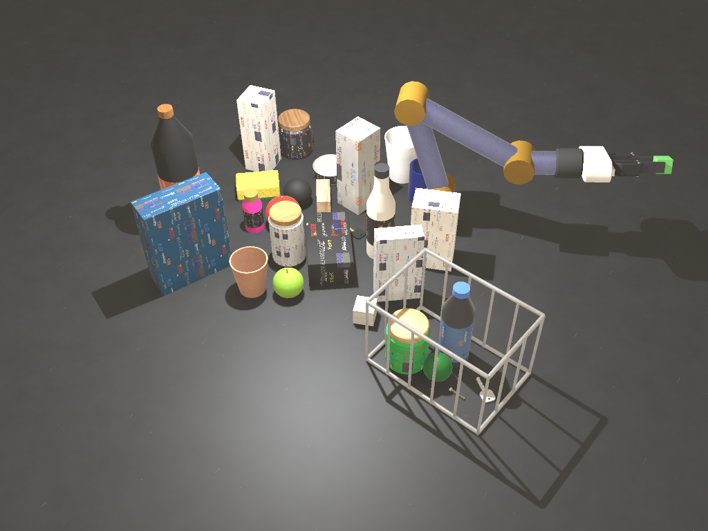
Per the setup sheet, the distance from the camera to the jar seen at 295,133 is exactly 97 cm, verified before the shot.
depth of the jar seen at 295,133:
97 cm
